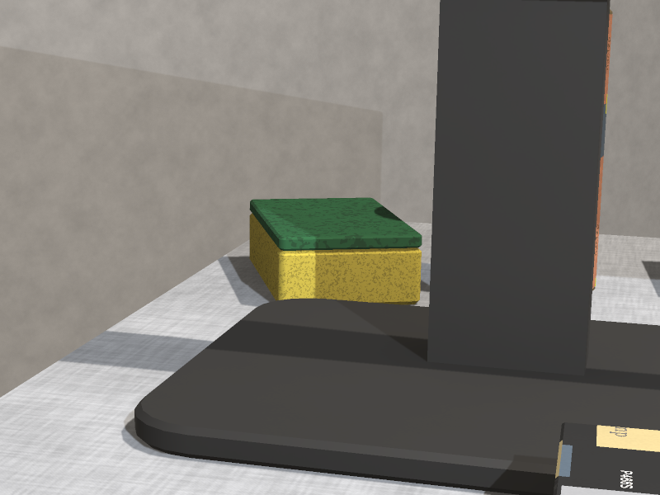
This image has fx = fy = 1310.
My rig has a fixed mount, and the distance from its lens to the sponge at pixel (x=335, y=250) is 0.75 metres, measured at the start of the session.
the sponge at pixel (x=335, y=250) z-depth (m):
0.75
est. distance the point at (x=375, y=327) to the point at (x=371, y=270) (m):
0.09
